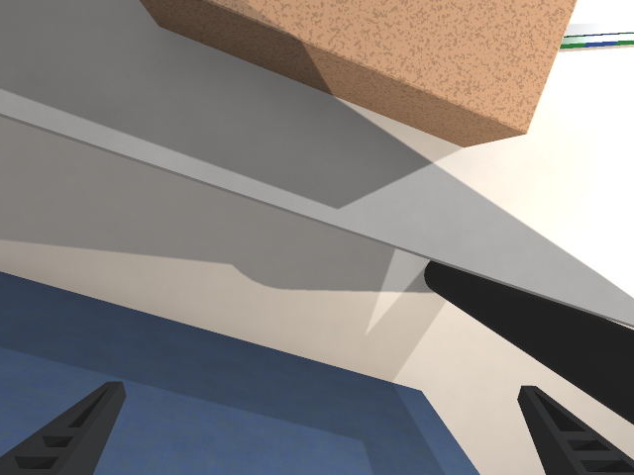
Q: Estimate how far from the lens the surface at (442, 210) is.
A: It's roughly 11.8 in from the lens.
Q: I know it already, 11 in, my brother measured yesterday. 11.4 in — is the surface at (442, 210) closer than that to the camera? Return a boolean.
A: True
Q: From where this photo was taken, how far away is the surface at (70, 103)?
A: It's 10.1 in away.
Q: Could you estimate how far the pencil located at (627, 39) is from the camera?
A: Depth: 10.6 in.
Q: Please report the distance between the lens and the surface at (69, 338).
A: The camera is 27.9 in from the surface at (69, 338).
